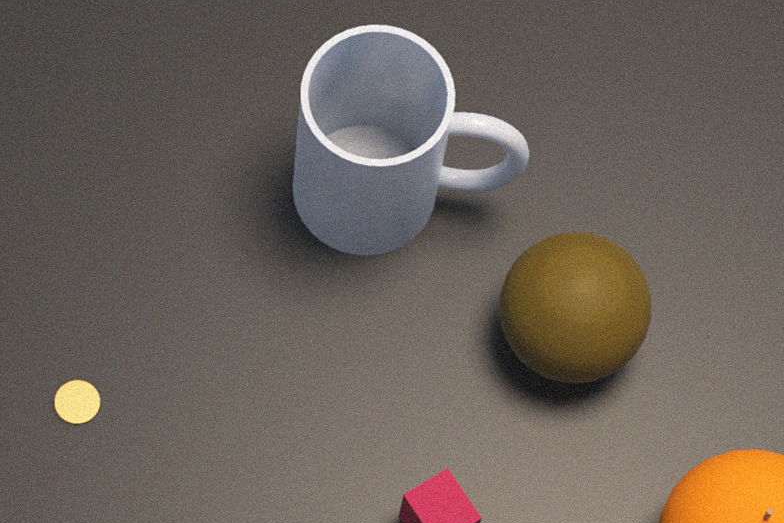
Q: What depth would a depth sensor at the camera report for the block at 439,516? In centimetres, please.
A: 130cm
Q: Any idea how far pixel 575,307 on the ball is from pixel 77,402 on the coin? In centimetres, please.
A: 23cm
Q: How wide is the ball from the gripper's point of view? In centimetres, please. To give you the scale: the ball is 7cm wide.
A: 7cm
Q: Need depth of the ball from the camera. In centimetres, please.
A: 139cm
